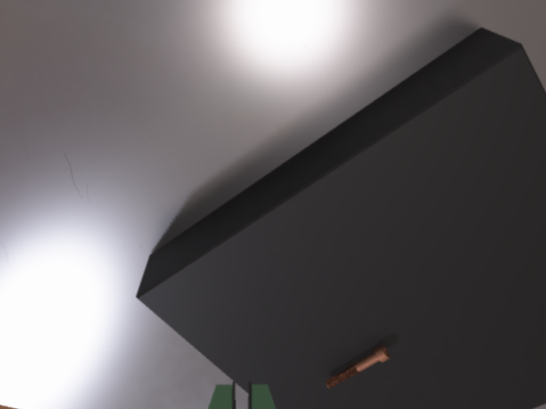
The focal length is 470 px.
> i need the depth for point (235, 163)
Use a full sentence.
Measured from the camera, point (235, 163) is 194 millimetres away.
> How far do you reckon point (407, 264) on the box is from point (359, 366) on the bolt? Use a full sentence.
In the real scene, point (407, 264) on the box and point (359, 366) on the bolt are separated by 54 millimetres, point to point.
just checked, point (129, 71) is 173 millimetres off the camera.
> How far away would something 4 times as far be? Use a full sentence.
That comes to 692 millimetres.
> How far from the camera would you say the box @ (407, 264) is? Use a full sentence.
Seen from the camera, the box @ (407, 264) lies at a depth of 185 millimetres.
